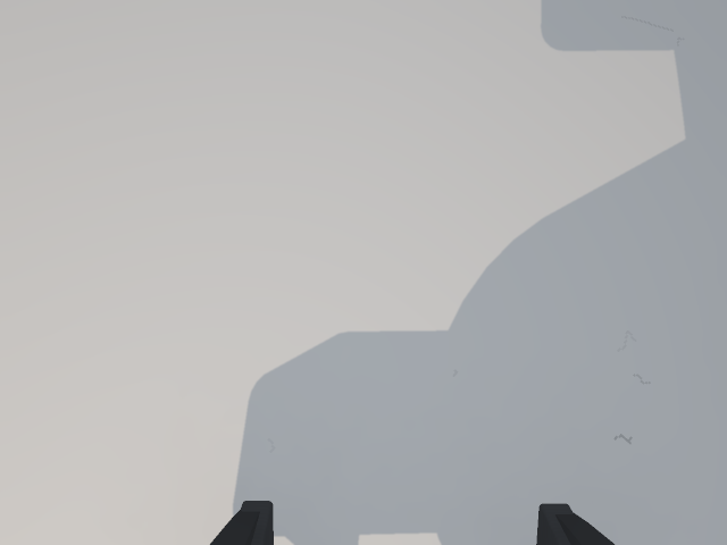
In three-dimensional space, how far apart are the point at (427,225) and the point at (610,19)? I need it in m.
about 0.08 metres
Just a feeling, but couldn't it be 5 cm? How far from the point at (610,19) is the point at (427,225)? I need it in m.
about 0.08 metres
